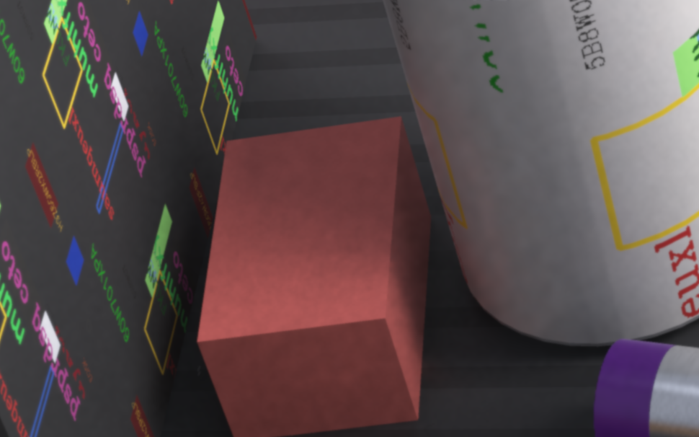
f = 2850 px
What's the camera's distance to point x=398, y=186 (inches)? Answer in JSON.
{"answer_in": 26}
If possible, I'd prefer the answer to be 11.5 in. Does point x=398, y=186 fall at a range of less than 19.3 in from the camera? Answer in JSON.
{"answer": false}
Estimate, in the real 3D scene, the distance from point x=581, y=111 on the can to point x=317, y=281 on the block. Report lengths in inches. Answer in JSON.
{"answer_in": 3.1}
